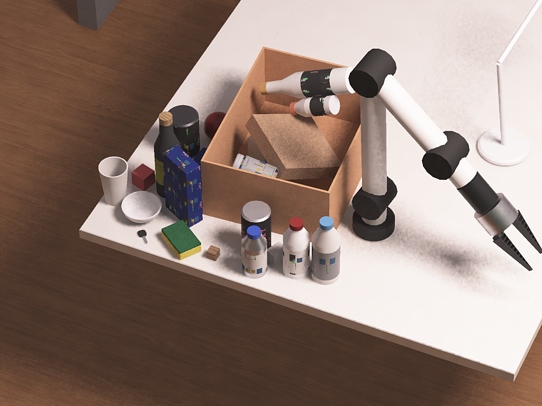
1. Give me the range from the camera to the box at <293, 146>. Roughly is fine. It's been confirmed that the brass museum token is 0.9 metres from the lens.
I'd say 5.1 metres.
